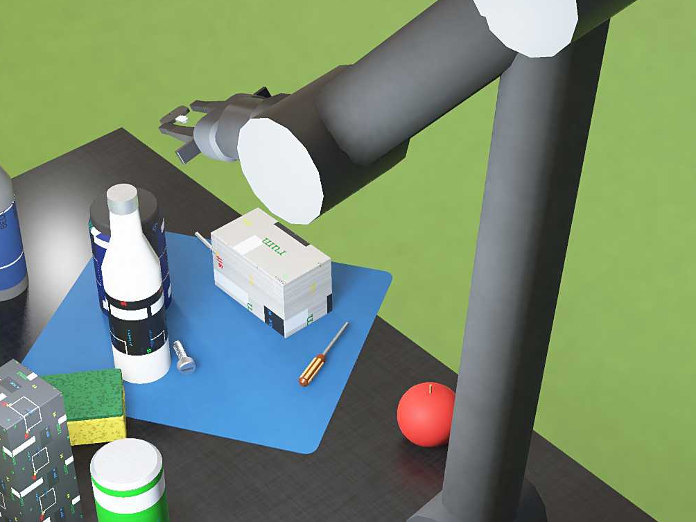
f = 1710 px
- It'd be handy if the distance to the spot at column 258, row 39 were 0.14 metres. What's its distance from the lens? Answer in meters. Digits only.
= 3.57
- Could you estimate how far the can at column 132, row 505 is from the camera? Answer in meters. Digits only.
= 1.55
